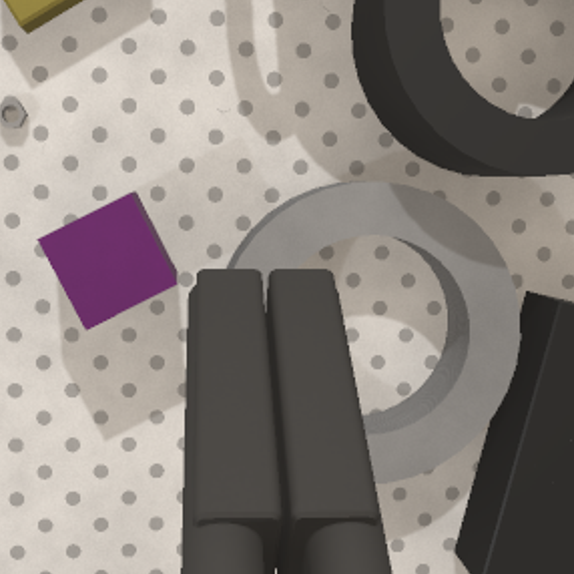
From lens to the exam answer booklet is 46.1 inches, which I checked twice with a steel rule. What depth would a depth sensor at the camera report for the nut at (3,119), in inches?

10.9 inches

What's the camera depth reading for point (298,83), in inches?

11.6 inches

